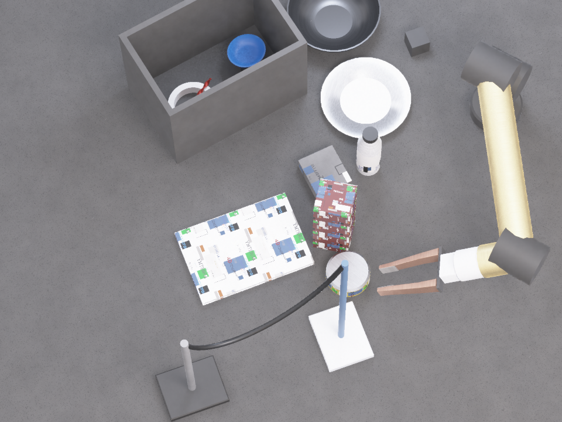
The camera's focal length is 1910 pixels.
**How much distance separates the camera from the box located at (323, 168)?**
approx. 373cm

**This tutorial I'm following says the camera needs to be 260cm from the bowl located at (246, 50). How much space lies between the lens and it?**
approx. 381cm

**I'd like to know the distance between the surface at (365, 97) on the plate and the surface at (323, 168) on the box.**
approx. 19cm

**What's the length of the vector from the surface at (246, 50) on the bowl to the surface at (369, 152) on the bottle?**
approx. 35cm

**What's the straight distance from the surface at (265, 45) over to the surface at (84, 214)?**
approx. 51cm

